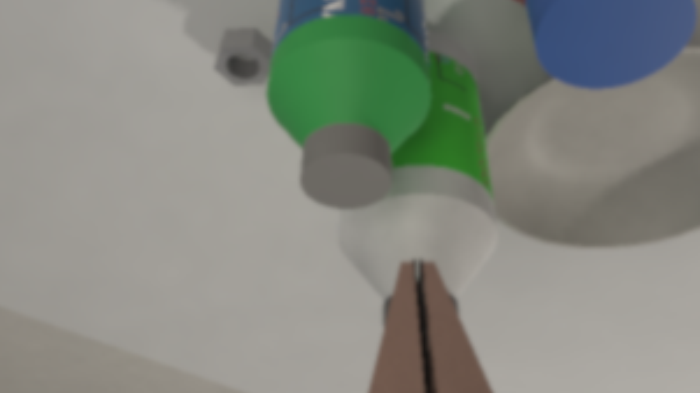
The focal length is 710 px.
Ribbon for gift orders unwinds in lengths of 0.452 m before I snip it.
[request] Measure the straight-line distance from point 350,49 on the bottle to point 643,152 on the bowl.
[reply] 0.238 m
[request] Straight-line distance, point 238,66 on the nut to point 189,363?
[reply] 0.383 m
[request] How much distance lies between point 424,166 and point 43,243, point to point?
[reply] 0.324 m
